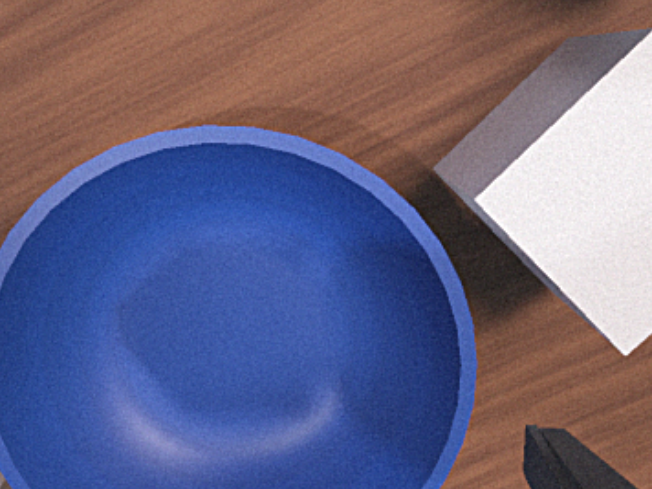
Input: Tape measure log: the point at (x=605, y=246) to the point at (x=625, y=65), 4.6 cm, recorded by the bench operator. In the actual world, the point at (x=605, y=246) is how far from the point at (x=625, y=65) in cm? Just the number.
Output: 4.6
